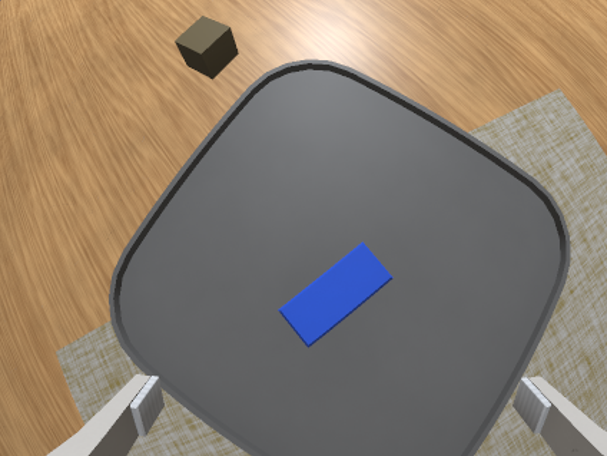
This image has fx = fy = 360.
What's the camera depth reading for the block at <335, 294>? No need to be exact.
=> 16 centimetres.
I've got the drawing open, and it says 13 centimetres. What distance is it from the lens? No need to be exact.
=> 13 centimetres.
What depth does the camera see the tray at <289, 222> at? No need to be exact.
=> 17 centimetres.
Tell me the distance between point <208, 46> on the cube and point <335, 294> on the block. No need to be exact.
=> 15 centimetres.
